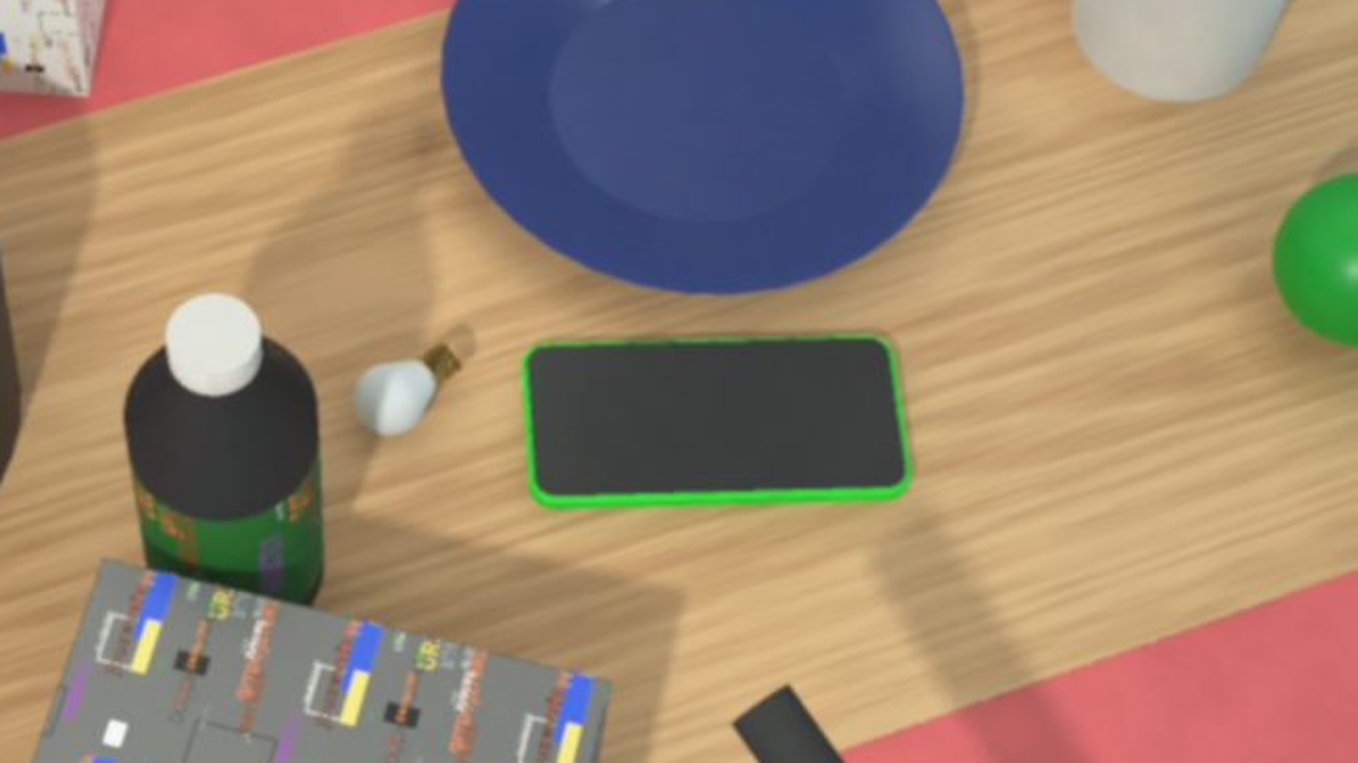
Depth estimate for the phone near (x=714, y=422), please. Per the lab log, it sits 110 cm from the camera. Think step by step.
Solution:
Distance from the camera ≈ 110.0 cm, as given
So the depth is 110.0 cm.
